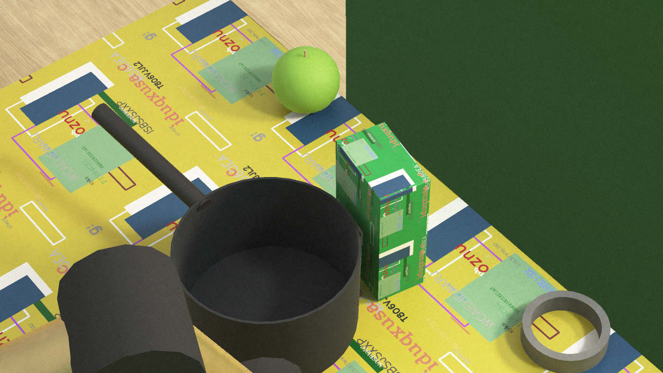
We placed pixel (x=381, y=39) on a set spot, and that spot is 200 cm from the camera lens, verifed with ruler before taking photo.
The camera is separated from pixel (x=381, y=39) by 200 cm.
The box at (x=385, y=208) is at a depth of 138.2 cm.
